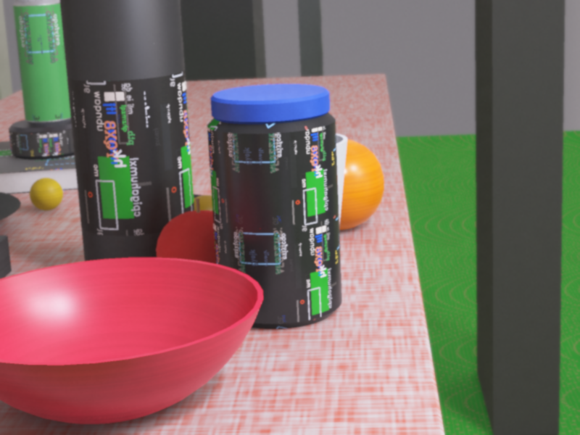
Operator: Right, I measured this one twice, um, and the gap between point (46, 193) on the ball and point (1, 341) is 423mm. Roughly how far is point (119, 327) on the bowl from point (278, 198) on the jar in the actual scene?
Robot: Straight line: 129mm.
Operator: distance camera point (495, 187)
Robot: Depth: 2055mm.
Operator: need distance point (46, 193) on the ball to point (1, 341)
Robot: 423mm
